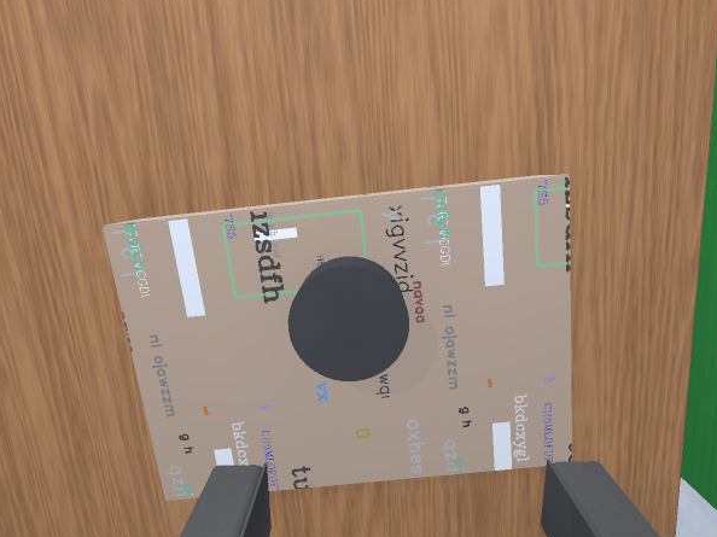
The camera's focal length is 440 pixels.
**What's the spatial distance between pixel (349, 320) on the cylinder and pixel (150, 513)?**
18 cm

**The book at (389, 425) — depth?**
20 cm

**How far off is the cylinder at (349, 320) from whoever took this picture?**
16 cm

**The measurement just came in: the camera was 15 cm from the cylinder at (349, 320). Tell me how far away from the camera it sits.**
15 cm

